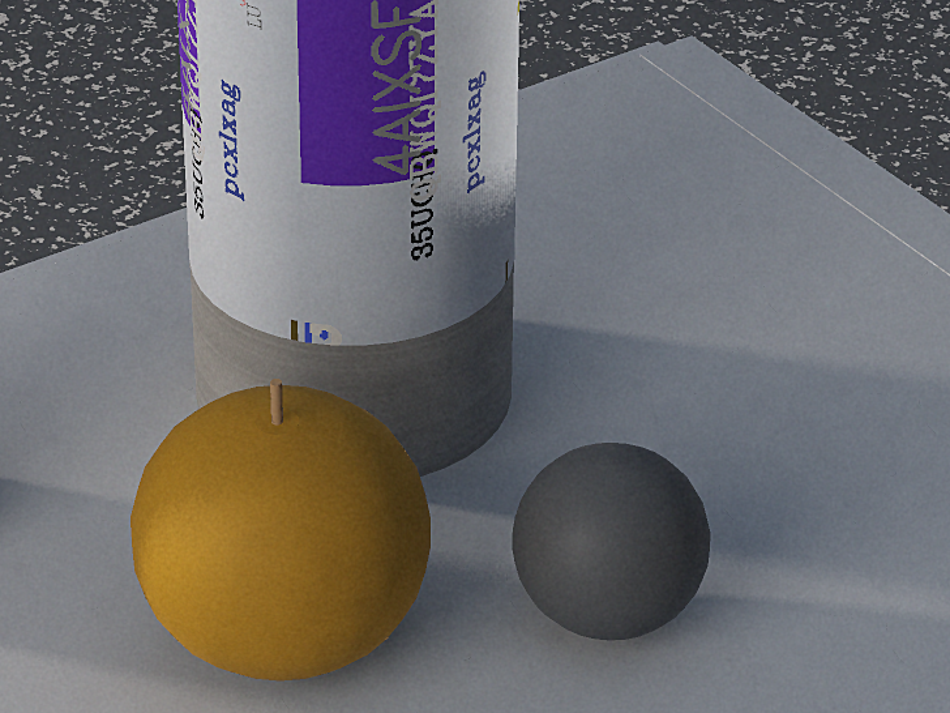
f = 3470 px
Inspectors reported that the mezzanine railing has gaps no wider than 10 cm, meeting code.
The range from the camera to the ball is 73 cm.
